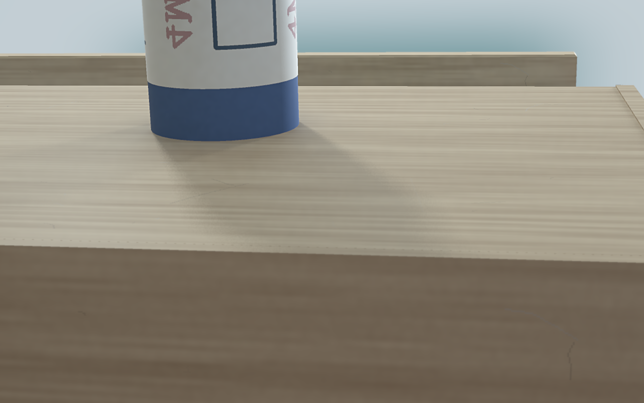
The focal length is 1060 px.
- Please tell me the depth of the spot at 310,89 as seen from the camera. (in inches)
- 15 inches.
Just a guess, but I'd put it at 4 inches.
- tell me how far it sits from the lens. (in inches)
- 15 inches.
